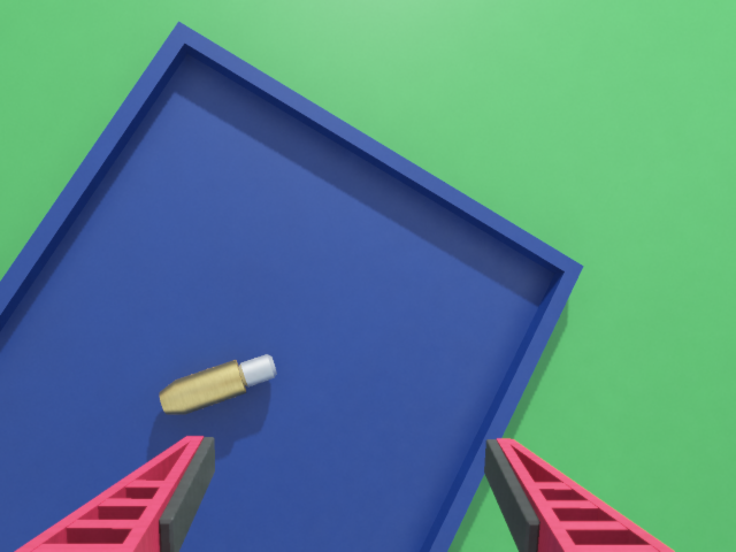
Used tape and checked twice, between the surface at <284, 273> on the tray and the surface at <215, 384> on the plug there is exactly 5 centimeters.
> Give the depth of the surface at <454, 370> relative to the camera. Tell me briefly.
Depth: 23.6 centimeters.
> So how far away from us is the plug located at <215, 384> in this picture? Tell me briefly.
The camera is 20.7 centimeters from the plug located at <215, 384>.
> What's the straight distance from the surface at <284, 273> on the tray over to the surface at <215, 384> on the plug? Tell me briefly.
No need to estimate: it's 5 centimeters.
